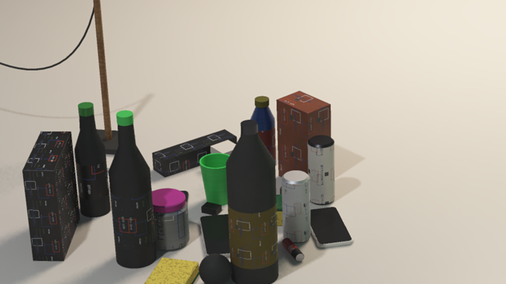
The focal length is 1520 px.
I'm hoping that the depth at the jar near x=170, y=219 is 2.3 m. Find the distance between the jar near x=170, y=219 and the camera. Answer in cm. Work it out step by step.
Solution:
Real span ≈ 11.7 cm
Edges: (169, 188), (173, 250)
Span in the image = √((173 − 169)² + (250 − 188)²) = 62 px
Depth = focal length × real span / span in the image = 1520 × 11.7 / 62 = 286.8 cm
